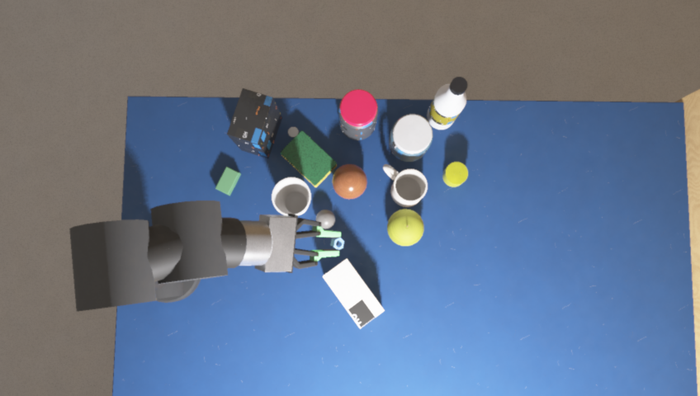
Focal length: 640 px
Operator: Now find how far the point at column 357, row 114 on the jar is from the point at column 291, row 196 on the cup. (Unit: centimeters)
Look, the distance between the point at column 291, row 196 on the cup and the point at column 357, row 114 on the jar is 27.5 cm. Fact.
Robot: As the crow flies, the point at column 291, row 196 on the cup to the point at column 357, row 114 on the jar is 27.5 cm.
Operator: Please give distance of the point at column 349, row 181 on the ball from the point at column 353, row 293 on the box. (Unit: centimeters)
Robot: Taking depth into account, the point at column 349, row 181 on the ball and the point at column 353, row 293 on the box are 25.4 cm apart.
